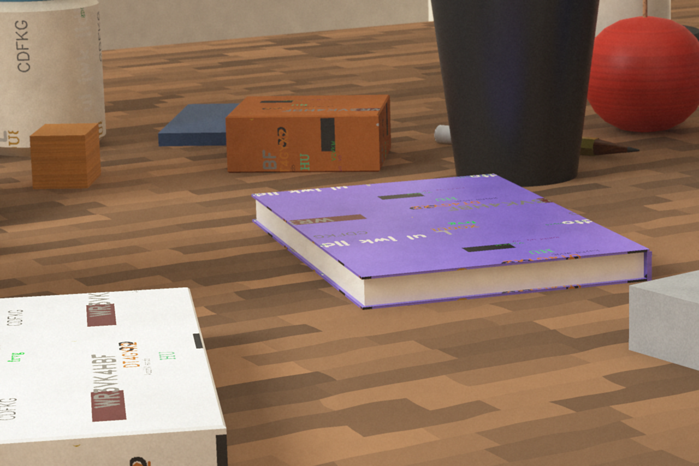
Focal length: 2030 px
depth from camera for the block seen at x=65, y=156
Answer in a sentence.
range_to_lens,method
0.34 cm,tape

Roughly 100.1 cm. The 0.34 cm figure must have the wrong number or unit.

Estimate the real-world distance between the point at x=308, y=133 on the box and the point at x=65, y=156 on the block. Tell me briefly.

Somewhere around 12.3 cm.

